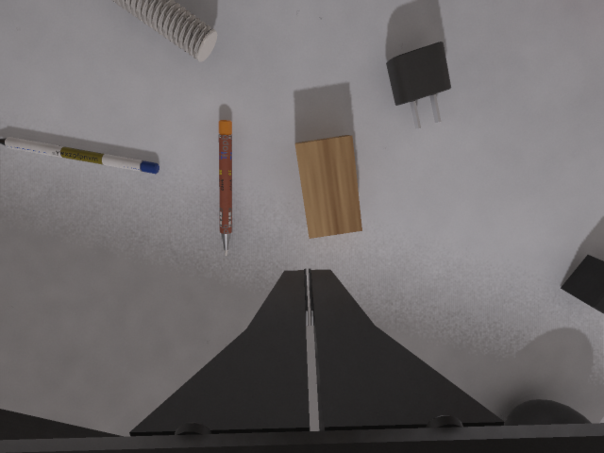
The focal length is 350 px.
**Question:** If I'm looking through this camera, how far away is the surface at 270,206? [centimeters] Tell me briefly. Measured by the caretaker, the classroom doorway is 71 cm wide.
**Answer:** Looks like 24.2 centimetres.

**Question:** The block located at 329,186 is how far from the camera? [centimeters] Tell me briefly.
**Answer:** Depth: 21.4 centimetres.

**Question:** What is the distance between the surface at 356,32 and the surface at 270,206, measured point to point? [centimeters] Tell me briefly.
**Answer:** That's roughly 12.3 centimetres.

